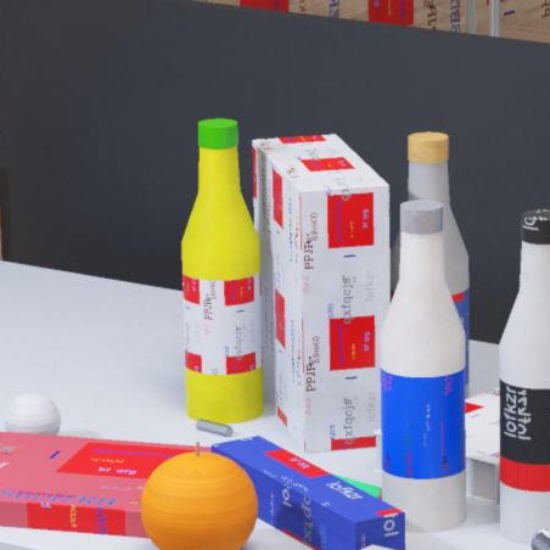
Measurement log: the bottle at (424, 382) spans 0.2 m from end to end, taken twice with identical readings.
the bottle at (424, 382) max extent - 0.2 m
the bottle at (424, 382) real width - 0.05 m
